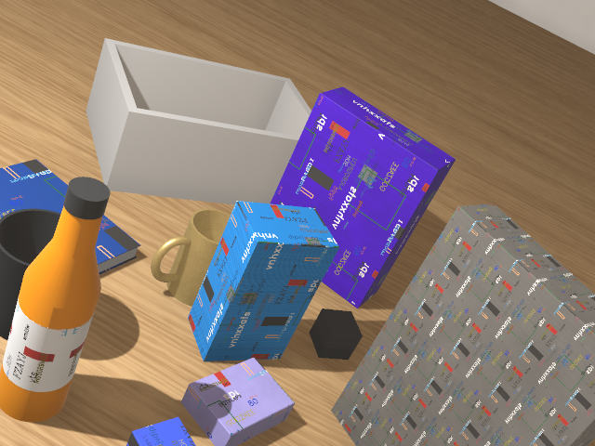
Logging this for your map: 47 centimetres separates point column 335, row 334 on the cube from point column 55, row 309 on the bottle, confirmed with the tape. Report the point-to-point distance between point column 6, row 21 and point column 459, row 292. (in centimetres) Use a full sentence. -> The vector from point column 6, row 21 to point column 459, row 292 has a length of 125.1 centimetres.
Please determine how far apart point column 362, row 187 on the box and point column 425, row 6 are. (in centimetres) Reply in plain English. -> Straight-line distance, point column 362, row 187 on the box to point column 425, row 6: 245.9 centimetres.
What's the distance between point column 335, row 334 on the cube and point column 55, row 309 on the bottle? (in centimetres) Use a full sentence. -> The 3D distance between point column 335, row 334 on the cube and point column 55, row 309 on the bottle comes to 47 centimetres.
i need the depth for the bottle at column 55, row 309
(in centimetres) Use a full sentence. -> The camera sees the bottle at column 55, row 309 at a depth of 73 centimetres.
